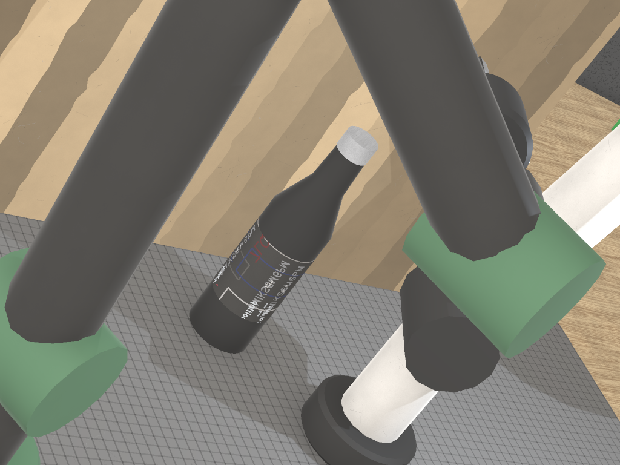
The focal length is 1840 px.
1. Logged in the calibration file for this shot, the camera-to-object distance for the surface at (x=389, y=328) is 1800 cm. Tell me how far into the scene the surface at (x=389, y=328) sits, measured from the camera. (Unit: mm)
Roughly 1796 mm. The 1800 cm figure must have the wrong number or unit.
